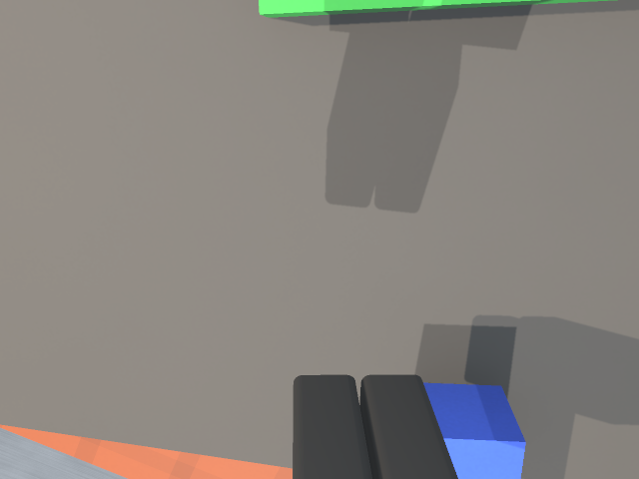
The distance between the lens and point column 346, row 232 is 12.2 centimeters.
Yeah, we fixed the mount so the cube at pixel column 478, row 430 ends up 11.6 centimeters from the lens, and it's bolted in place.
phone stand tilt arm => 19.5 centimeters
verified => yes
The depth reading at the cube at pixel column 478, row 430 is 11.6 centimeters.
